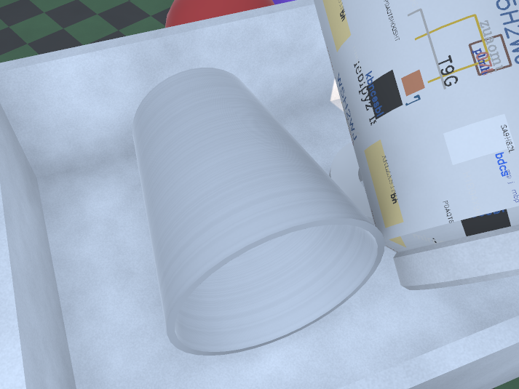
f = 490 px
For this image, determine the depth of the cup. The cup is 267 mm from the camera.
267 mm
